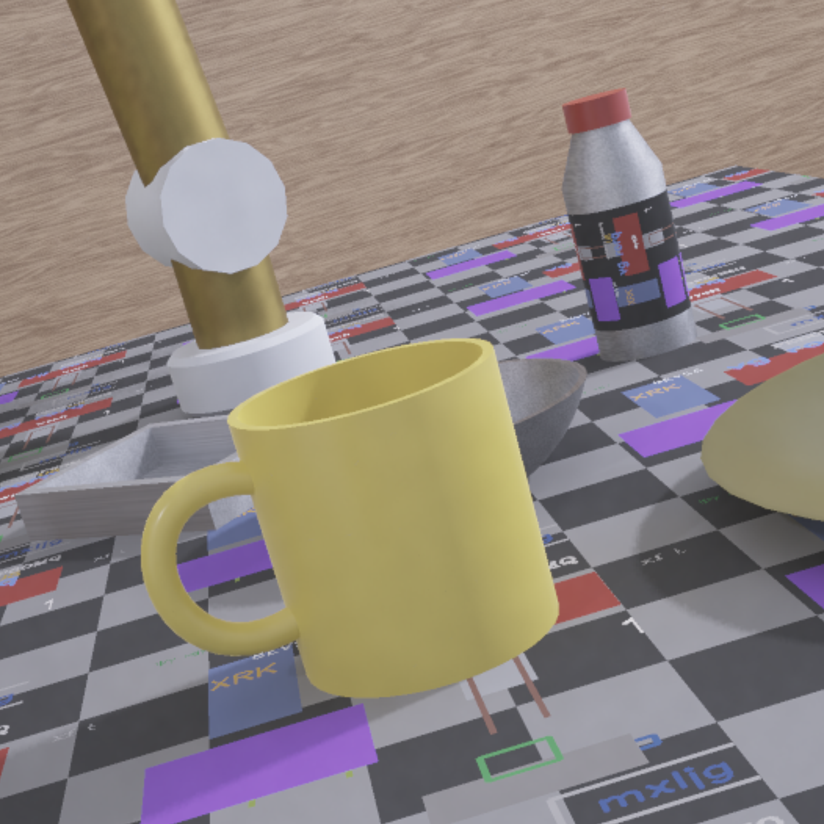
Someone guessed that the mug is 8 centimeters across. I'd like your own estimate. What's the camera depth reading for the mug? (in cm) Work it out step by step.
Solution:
Physical size ≈ 11.0 cm
Edges: (147, 585), (528, 488)
Size in pixels = √((528 - 147)² + (585 - 488)²) = 393 px
Focal length ≈ 1550 px
Distance = focal length · physical size / size in pixels = 1550 · 11.0 / 393 = 43.4 cm
